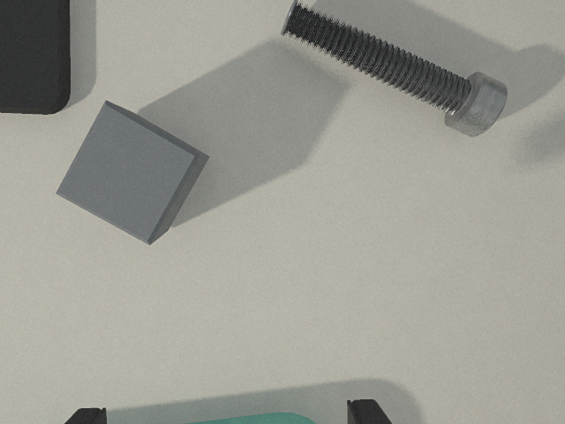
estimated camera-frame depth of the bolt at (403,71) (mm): 178
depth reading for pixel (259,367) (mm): 206
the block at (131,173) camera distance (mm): 154
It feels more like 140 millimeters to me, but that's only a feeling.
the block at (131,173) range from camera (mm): 154
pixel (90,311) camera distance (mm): 197
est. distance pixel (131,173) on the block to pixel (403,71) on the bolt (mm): 115
